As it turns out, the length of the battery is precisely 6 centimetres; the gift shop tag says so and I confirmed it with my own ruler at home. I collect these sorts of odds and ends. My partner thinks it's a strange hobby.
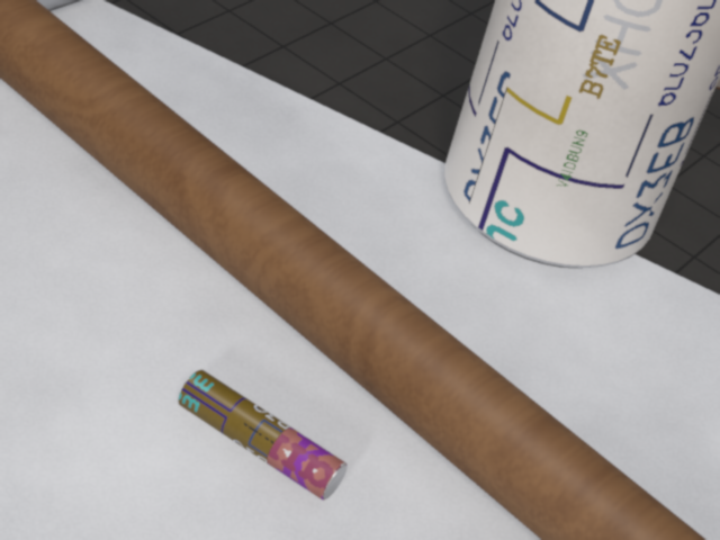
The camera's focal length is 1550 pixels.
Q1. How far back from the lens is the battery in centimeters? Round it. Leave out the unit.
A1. 49

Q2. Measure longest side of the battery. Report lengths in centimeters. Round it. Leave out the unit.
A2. 6

